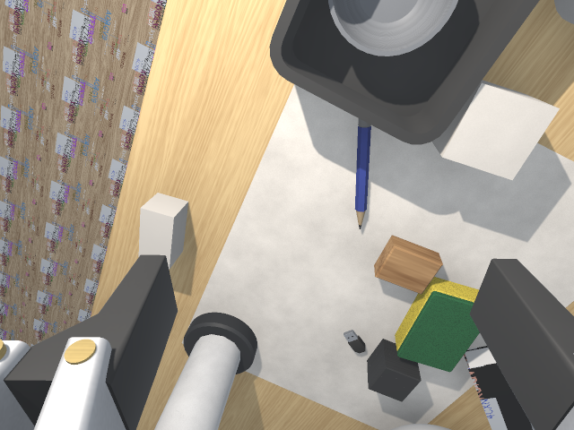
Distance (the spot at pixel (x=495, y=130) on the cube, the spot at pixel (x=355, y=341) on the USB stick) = 27cm
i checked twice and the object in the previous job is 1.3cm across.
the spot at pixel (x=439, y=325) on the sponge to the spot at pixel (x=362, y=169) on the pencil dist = 17cm
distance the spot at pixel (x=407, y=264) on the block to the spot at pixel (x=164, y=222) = 23cm
